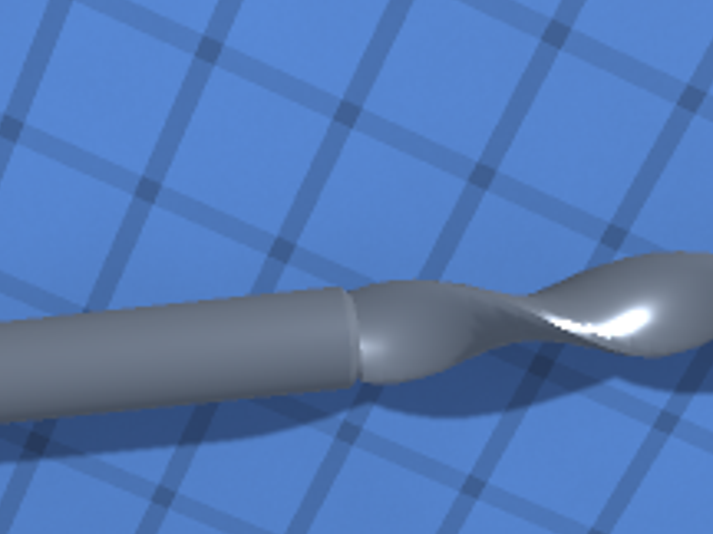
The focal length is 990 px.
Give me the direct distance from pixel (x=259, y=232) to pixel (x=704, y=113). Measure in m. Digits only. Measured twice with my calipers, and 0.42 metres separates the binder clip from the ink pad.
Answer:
0.055
